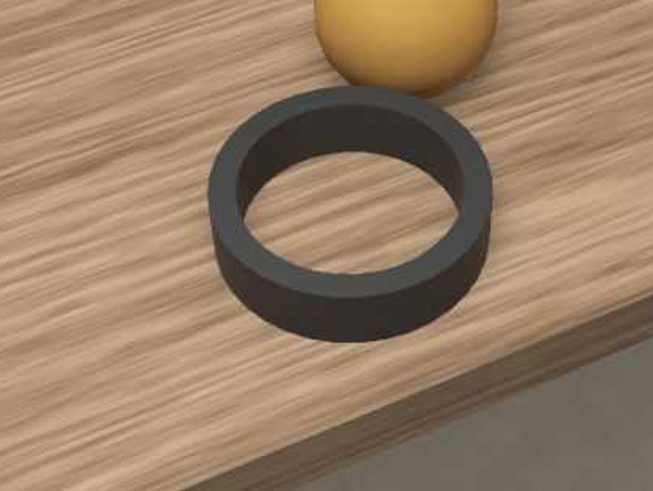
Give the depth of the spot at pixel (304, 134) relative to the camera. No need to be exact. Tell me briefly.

Around 53 cm.

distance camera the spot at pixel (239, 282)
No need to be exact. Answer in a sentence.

I'd estimate 49 cm.

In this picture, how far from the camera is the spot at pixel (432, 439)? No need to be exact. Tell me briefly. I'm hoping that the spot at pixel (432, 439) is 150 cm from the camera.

Depth: 152 cm.

